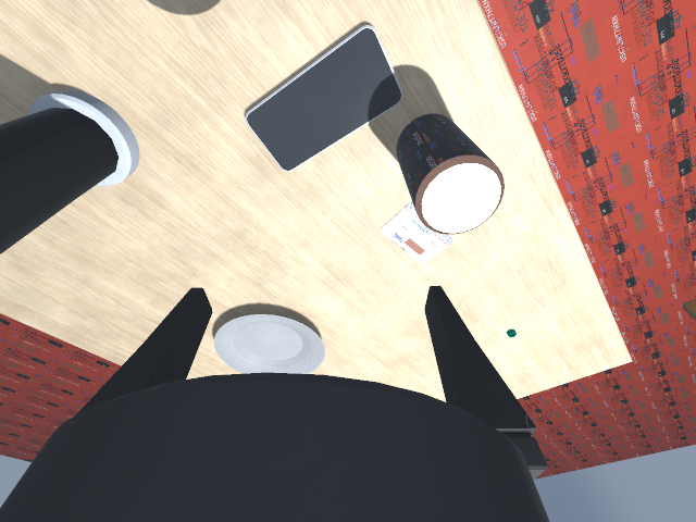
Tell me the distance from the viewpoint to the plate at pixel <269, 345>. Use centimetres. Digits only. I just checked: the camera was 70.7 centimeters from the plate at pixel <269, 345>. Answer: 70.7
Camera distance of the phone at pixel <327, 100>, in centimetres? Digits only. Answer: 38.5
